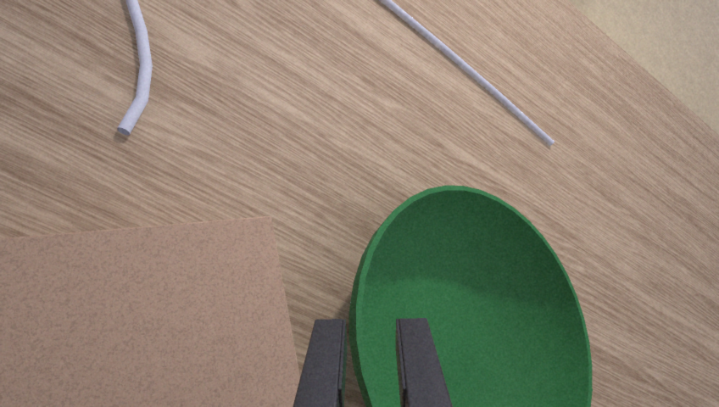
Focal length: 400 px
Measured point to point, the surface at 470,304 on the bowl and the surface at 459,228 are 5.2 centimeters apart.
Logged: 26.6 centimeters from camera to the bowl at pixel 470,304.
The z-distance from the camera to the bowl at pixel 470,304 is 26.6 centimeters.
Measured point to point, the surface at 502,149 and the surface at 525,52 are 14.5 centimeters apart.
